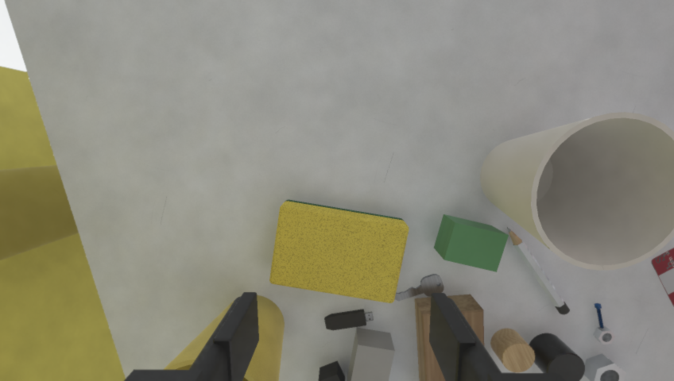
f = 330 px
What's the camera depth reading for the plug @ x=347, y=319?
0.292 m
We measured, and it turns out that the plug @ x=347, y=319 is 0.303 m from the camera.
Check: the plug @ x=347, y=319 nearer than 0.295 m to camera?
No
